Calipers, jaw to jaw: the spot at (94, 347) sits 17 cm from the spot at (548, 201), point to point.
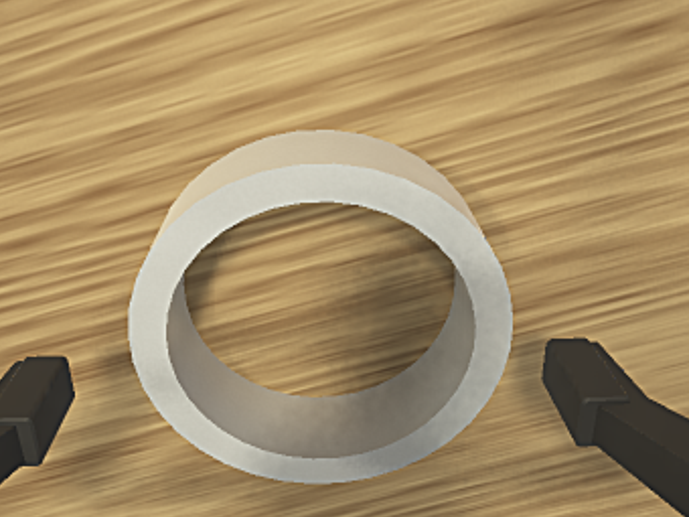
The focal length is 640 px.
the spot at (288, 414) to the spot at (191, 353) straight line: 4.4 cm
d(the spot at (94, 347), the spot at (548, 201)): 17 cm
